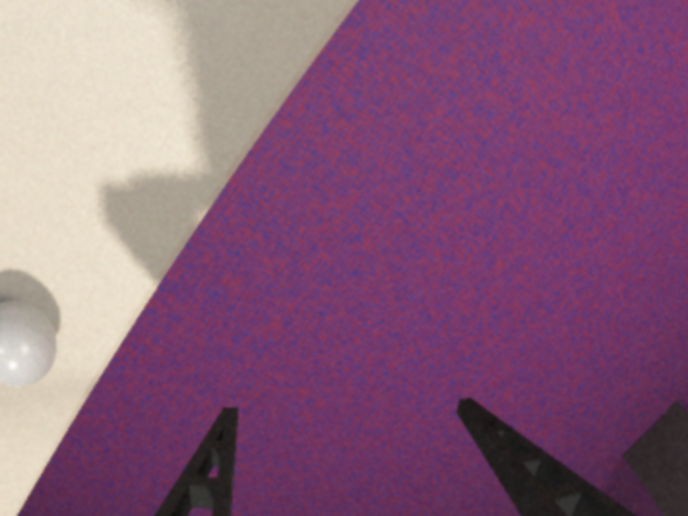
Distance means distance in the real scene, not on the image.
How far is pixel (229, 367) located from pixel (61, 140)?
97.5 cm

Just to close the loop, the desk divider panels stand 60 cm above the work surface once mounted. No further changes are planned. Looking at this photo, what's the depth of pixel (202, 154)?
10.6 cm

